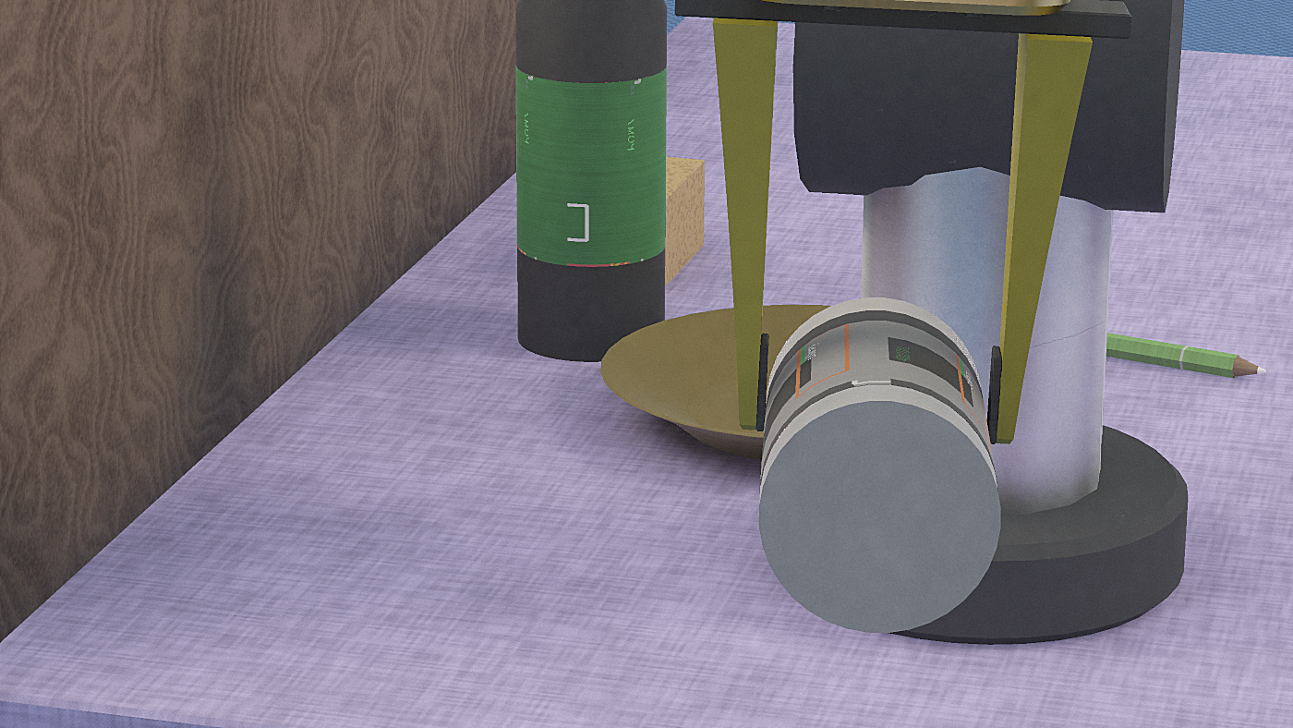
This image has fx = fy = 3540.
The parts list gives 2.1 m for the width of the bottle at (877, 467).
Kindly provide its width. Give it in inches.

2.1 m can't be right. It looks like about 2.1 inches.

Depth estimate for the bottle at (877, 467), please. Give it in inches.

32.1 inches

